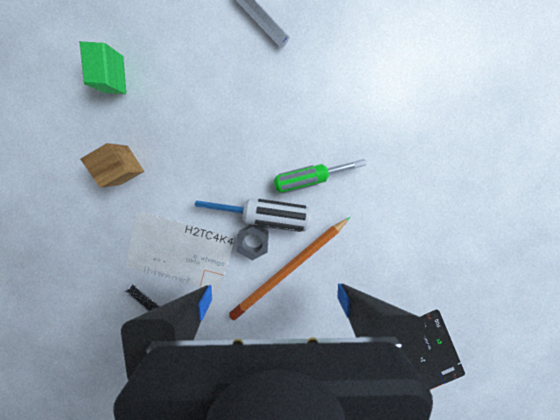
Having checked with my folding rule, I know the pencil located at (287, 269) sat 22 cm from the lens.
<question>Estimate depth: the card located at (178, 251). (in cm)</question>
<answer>22.3</answer>
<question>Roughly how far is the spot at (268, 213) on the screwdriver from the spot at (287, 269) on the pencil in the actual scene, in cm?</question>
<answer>6.3</answer>
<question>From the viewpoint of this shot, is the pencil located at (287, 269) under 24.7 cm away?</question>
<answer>yes</answer>
